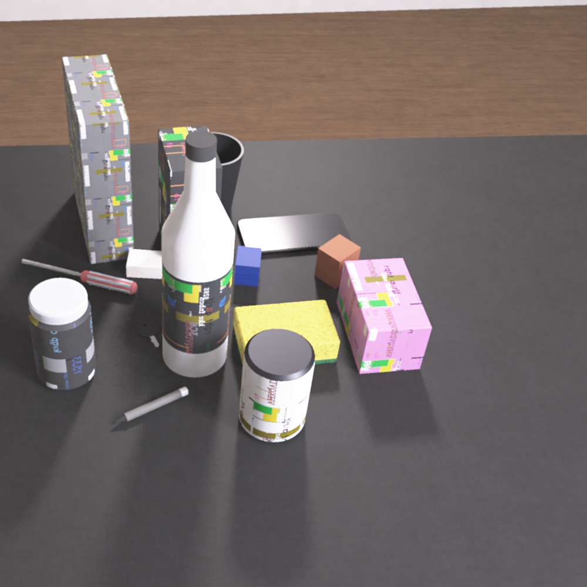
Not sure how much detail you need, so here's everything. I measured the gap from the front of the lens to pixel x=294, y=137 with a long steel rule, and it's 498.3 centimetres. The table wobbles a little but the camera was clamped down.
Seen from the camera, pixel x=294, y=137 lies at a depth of 498.3 centimetres.
